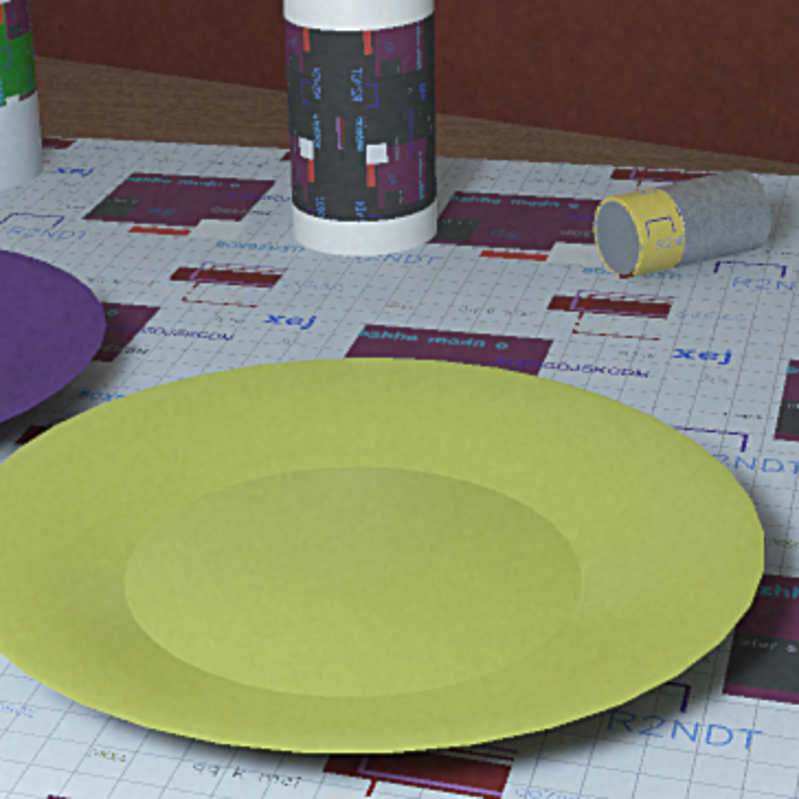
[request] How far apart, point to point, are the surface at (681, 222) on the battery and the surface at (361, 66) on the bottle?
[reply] 0.139 m
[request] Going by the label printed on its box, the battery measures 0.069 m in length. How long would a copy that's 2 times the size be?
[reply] 0.138 m
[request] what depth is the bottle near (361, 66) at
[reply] 0.822 m
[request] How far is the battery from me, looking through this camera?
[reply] 0.796 m
